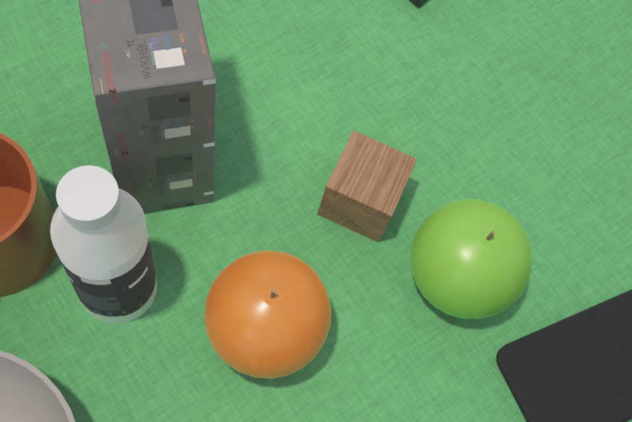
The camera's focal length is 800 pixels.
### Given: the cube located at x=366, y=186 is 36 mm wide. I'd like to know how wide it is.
The cube located at x=366, y=186 measures 36 mm across.

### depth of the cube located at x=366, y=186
The camera is separated from the cube located at x=366, y=186 by 404 mm.

